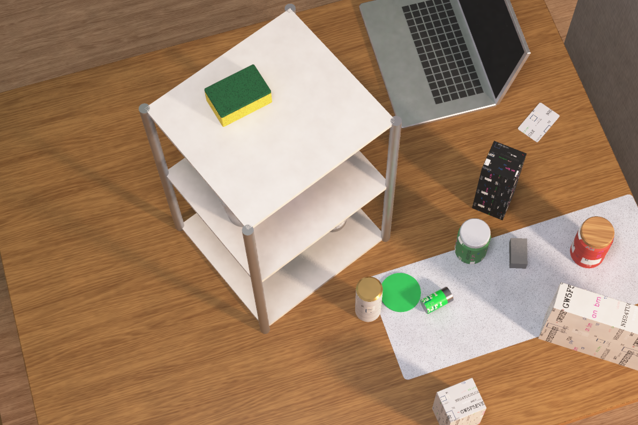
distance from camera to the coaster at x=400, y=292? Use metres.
2.56 metres
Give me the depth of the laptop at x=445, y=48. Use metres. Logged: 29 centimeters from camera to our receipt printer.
2.78 metres
